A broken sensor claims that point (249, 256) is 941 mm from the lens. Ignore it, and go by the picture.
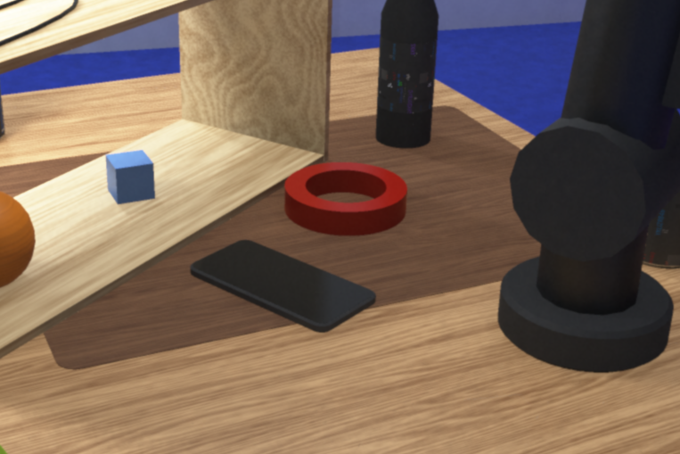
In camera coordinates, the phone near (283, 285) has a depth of 919 mm.
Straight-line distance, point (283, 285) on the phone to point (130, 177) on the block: 214 mm.
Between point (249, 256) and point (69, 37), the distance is 252 mm.
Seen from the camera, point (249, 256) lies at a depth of 963 mm.
